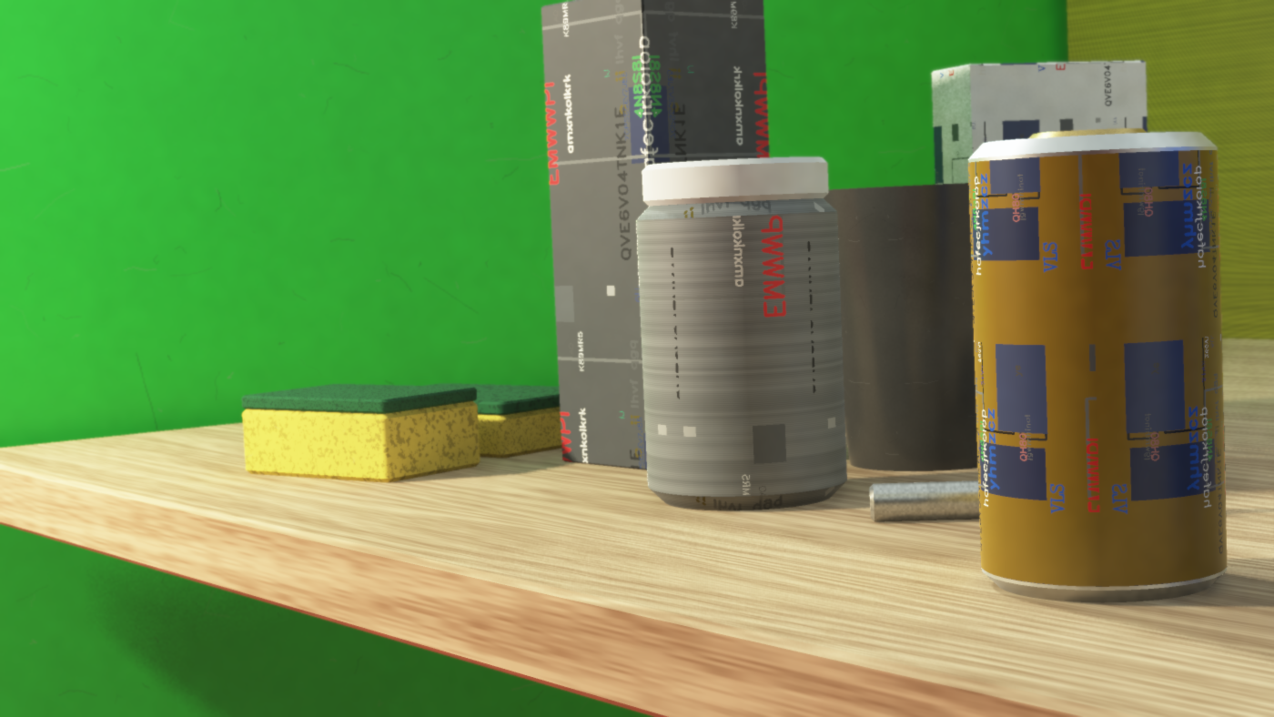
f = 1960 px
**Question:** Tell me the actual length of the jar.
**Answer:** Approximately 12.4cm

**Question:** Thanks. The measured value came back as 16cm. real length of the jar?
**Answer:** 16cm

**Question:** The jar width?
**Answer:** Approximately 9.3cm

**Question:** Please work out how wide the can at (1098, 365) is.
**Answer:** Approximately 8.3cm

